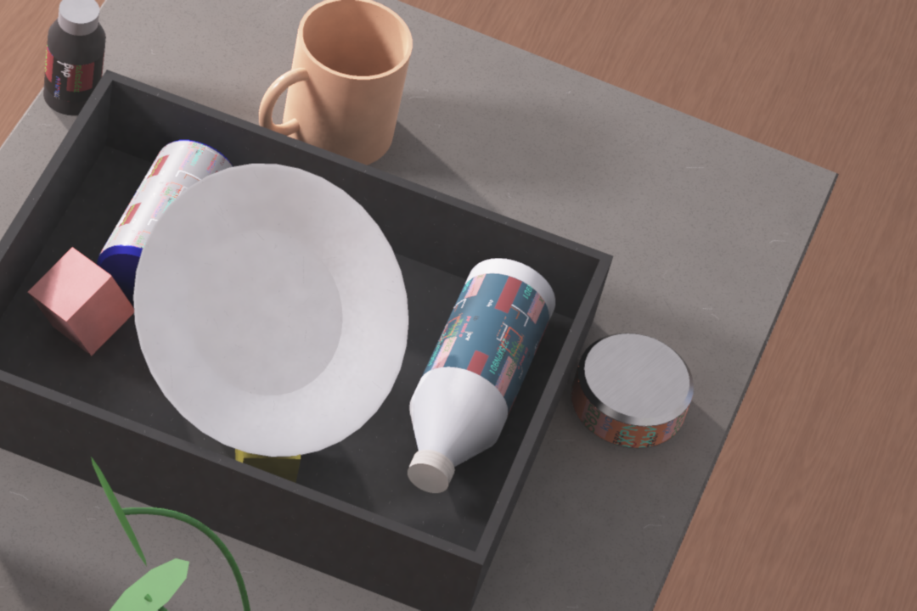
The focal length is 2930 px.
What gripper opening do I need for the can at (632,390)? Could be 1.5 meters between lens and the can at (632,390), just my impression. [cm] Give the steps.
Depth: about 210.3 cm
Endpoints: (576, 372), (687, 409)
Size in pixels = sqrt((687 - 576)^2 + (409 - 372)^2) = 117 px
True size = depth * size in pixels / focal length = 210.3 * 117 / 2930 = 8.4 cm
